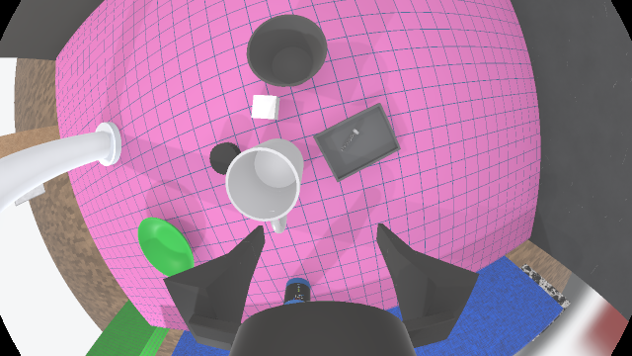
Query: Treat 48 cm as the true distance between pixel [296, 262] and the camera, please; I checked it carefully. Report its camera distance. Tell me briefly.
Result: 48 cm, going by the figure you gave.
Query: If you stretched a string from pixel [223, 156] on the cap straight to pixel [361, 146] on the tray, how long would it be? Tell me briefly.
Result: It comes to 27 cm.
